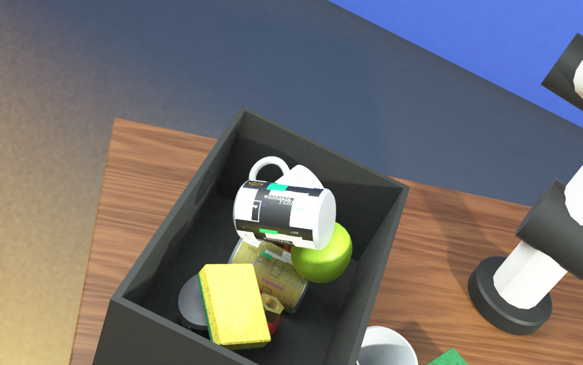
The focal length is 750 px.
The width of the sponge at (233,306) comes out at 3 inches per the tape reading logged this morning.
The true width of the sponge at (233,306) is 3 inches.
